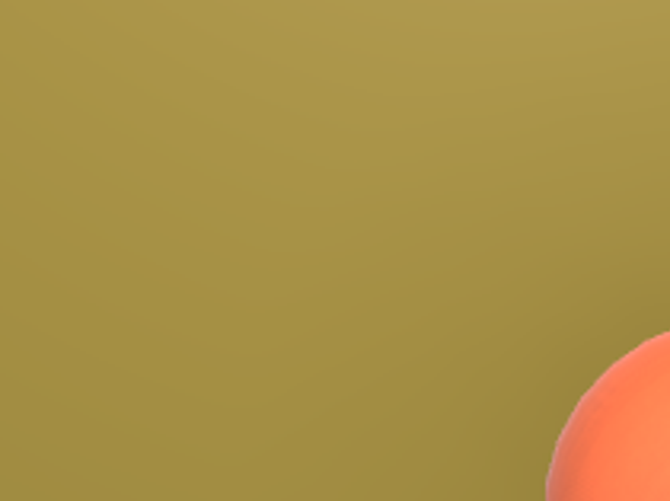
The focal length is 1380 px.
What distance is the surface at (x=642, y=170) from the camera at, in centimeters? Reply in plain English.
Somewhere near 16.2 cm.
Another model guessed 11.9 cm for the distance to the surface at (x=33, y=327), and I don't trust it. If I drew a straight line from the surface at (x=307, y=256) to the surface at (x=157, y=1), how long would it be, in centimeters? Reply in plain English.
I get 3.5 cm.
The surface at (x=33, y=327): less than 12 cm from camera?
No
